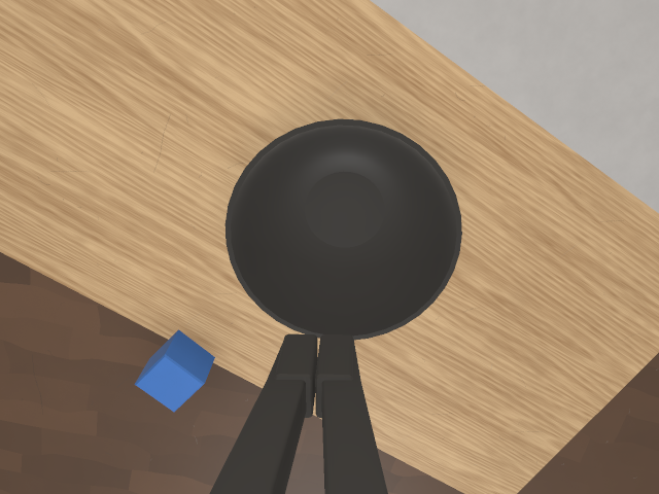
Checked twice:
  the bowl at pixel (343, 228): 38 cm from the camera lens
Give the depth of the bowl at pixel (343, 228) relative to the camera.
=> 38 cm.
